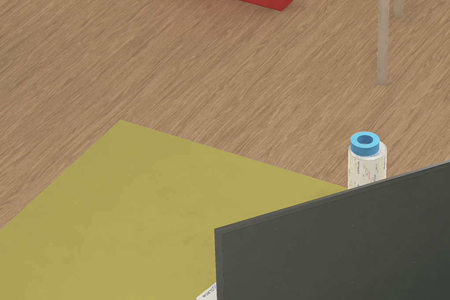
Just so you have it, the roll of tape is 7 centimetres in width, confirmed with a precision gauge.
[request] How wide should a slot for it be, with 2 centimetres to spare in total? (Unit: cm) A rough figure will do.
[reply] It works out to 9 centimetres.
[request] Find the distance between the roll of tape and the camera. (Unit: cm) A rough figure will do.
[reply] The roll of tape has a depth from the camera of 455 centimetres.
